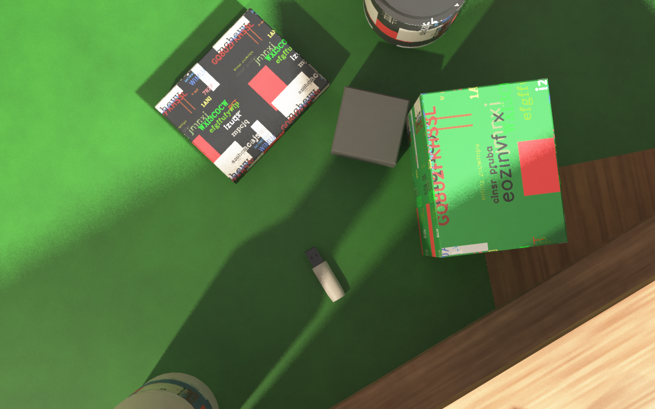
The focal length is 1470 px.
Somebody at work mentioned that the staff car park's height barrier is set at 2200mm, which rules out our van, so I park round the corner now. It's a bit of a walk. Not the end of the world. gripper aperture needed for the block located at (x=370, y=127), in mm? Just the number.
42

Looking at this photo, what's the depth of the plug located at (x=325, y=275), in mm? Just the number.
976

